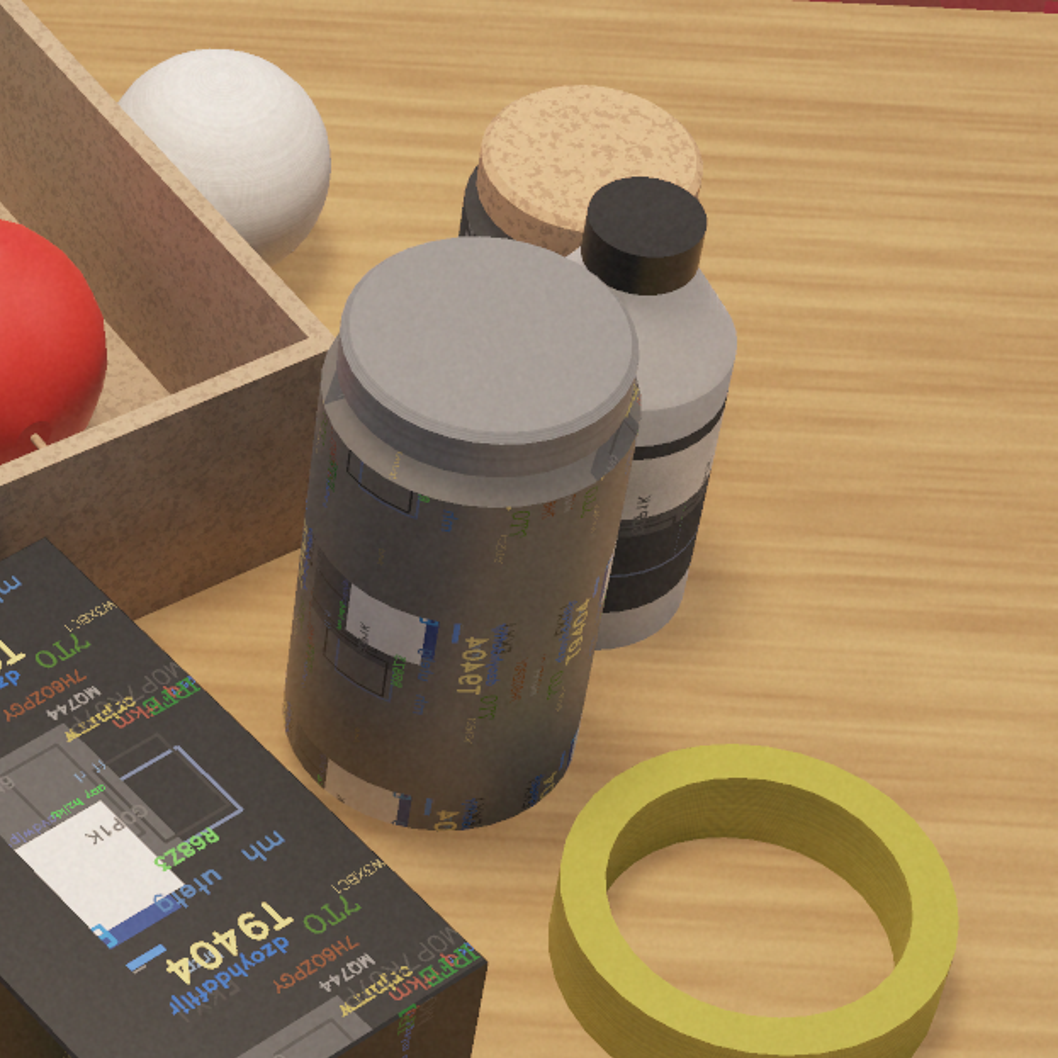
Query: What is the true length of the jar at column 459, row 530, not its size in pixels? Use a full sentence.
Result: The longest visible dimension of the jar at column 459, row 530 is 157 millimeters.
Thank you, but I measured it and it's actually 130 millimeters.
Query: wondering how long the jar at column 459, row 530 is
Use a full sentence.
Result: The true length of the jar at column 459, row 530, not its pixel size, is 130 millimeters.
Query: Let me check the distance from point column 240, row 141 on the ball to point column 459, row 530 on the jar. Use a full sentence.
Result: A straight line from point column 240, row 141 on the ball to point column 459, row 530 on the jar would be 178 millimeters long.
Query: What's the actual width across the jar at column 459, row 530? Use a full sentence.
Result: The physical width of the jar at column 459, row 530 comes out to 63 millimeters.
